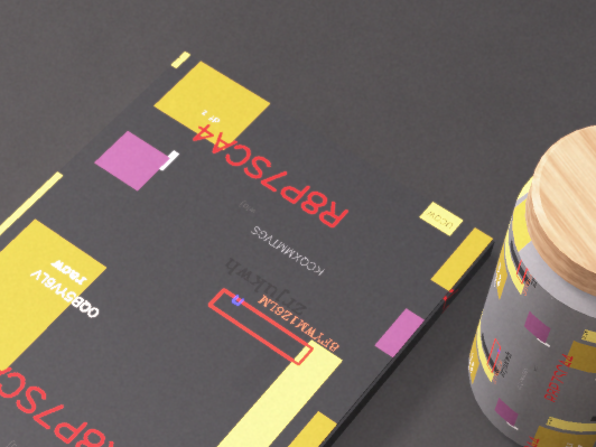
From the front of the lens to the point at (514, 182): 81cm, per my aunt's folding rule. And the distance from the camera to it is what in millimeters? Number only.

810

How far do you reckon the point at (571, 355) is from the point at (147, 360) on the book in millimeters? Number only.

190

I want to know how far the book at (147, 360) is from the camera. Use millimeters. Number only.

720

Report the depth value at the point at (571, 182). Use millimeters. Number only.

630

